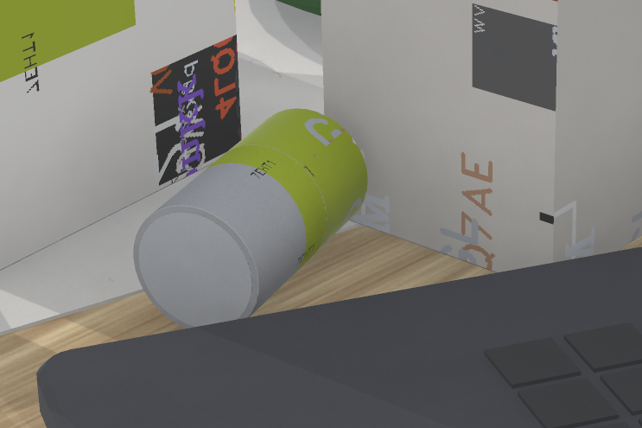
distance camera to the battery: 50 cm
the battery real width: 3 cm
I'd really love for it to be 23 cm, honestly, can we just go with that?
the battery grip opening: 3 cm
